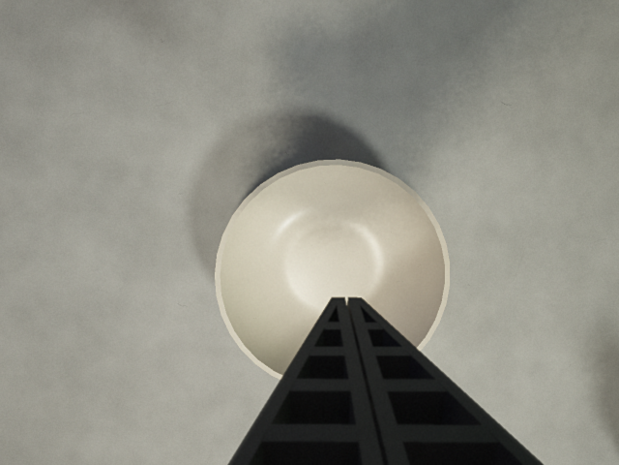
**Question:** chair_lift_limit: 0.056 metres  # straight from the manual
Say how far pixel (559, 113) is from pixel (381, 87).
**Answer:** Approximately 0.118 metres

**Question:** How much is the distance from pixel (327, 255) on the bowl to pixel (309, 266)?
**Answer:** Approximately 0.014 metres

